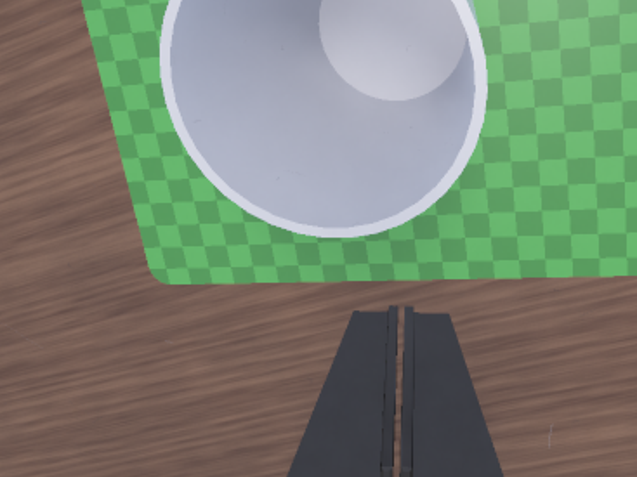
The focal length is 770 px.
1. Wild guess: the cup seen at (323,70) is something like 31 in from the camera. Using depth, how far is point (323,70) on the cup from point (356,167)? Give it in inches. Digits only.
2.2
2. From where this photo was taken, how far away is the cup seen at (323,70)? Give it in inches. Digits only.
11
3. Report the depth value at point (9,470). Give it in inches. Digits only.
17.3
